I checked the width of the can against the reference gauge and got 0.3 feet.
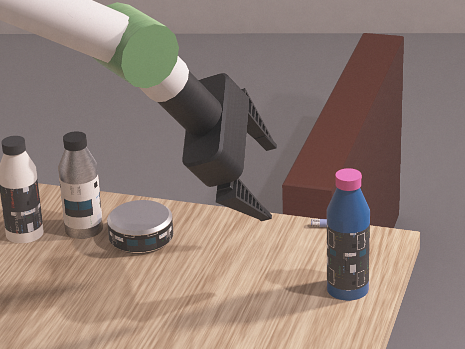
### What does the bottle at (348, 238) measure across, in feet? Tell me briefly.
0.2 feet

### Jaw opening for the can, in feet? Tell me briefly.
It's 0.3 feet.

